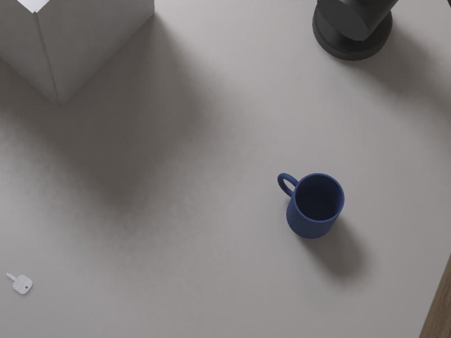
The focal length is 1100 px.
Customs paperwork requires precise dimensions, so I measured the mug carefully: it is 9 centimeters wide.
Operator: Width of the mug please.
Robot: 9 centimeters.
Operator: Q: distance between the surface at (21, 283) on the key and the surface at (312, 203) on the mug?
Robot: 51 centimeters.
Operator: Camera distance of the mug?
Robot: 188 centimeters.
